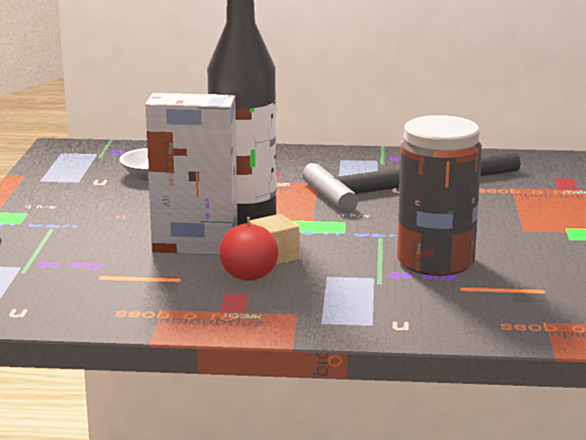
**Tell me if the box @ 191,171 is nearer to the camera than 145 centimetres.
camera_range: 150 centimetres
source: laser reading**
no

